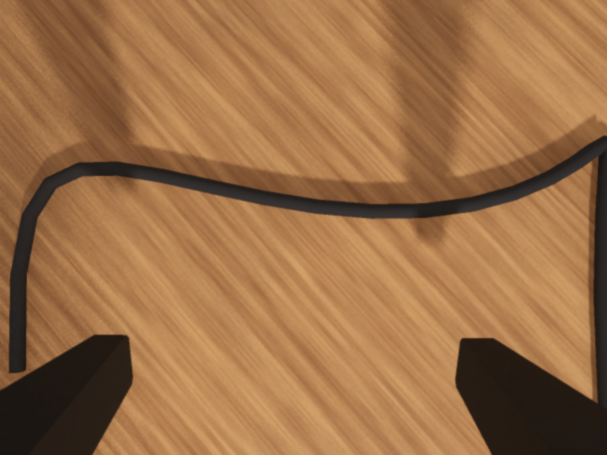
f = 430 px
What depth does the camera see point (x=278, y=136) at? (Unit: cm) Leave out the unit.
12.8
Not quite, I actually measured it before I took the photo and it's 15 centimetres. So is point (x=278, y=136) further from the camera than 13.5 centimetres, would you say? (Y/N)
Y.
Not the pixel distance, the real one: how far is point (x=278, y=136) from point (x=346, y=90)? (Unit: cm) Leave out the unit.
2.9
